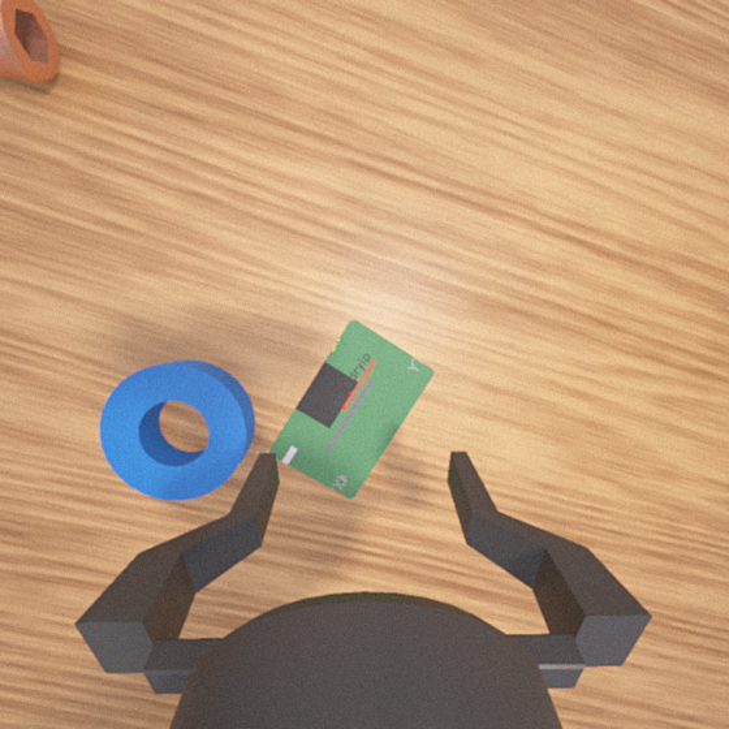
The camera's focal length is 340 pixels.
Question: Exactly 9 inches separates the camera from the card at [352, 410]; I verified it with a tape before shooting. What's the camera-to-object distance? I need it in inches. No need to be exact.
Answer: 9 inches.

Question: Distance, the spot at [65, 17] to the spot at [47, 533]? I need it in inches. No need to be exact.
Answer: 12 inches.

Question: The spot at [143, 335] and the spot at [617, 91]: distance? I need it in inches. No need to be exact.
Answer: 13 inches.

